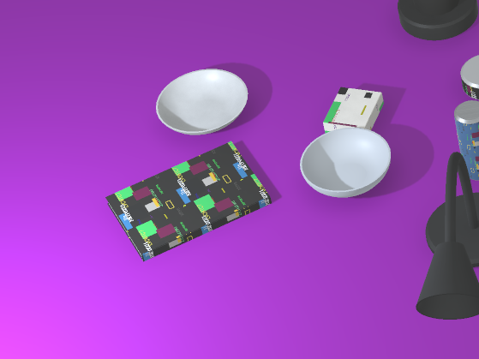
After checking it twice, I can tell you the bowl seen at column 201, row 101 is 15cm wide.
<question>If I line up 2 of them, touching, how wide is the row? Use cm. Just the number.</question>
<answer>30</answer>
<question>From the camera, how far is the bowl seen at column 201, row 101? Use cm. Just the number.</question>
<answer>404</answer>
